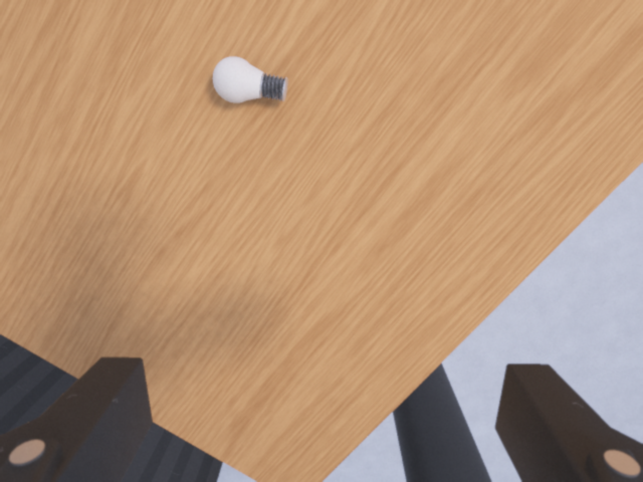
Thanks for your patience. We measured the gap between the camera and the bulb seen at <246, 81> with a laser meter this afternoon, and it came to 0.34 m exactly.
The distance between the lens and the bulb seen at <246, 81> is 0.34 m.
